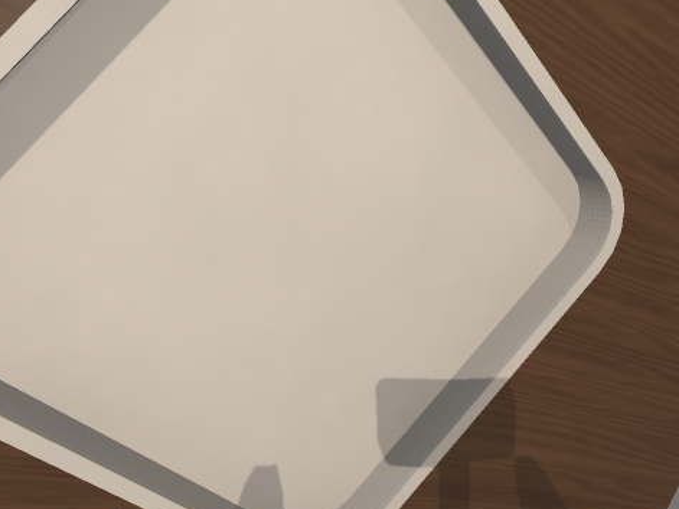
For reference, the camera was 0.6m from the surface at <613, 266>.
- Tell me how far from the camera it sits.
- 0.6m
